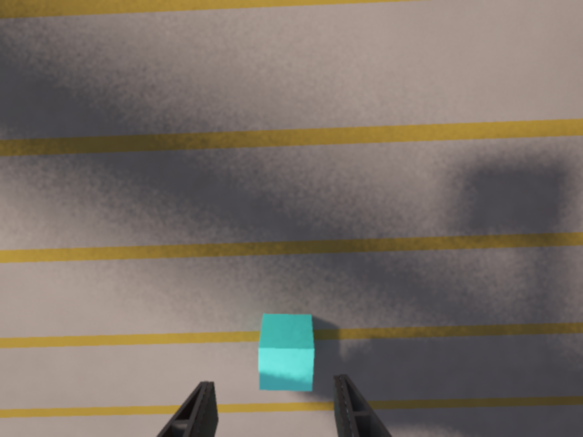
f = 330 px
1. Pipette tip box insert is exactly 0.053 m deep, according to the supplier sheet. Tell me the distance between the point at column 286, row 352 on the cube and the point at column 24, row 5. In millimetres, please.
That's roughly 157 mm.
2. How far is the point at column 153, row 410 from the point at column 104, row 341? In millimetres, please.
49 mm or so.
